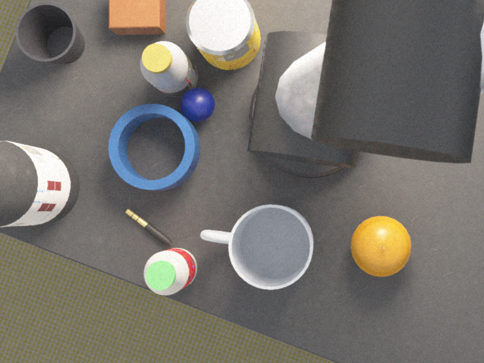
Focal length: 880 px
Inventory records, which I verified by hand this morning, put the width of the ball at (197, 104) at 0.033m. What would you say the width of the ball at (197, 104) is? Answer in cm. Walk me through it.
Real span ≈ 3.3 cm (given)
There's nothing to calculate: the width is 3.3 cm.
